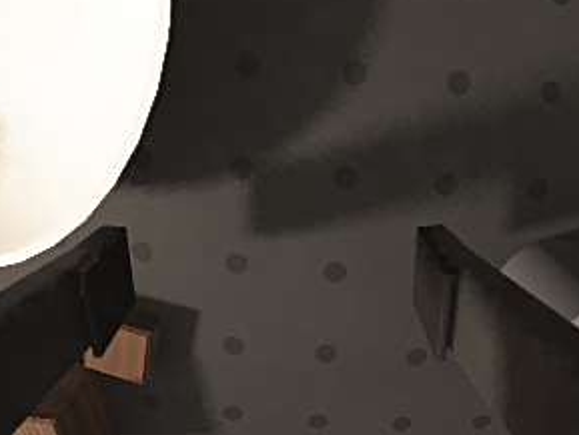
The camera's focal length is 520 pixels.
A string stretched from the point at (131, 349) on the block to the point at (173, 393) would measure 3 centimetres.
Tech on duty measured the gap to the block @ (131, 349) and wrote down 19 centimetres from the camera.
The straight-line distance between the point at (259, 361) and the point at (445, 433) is 9 centimetres.
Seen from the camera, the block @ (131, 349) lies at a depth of 19 centimetres.
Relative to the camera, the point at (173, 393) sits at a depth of 21 centimetres.
